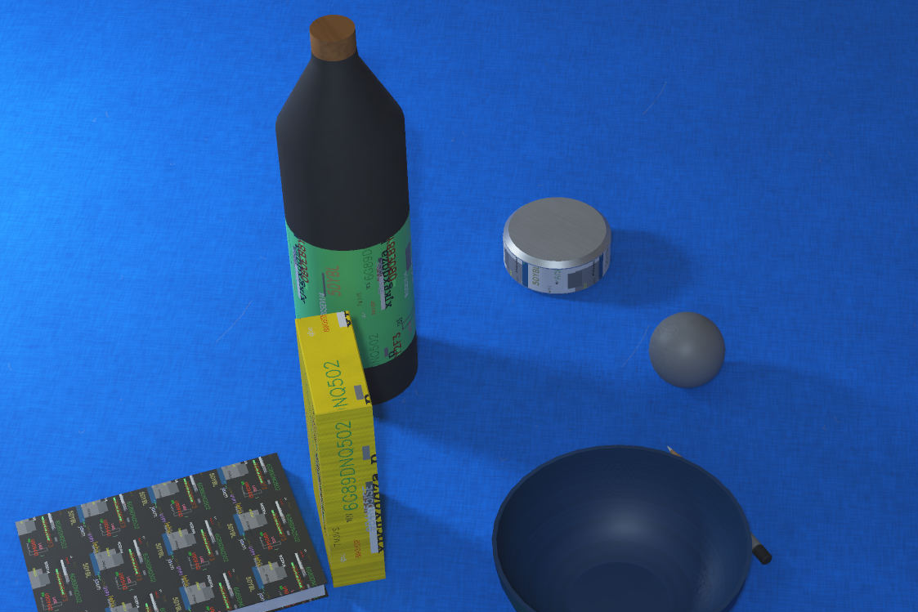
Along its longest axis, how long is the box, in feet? 0.6 feet
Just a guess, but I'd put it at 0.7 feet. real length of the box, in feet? 0.6 feet
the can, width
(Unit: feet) 0.3 feet
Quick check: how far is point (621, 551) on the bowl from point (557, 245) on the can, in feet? 1 foot
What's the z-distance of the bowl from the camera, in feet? 4.7 feet
